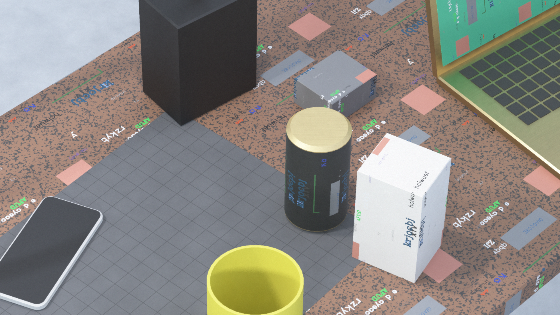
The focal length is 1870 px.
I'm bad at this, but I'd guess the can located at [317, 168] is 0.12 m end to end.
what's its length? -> 0.13 m
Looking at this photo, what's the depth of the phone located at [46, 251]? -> 1.89 m
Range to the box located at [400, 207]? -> 1.82 m
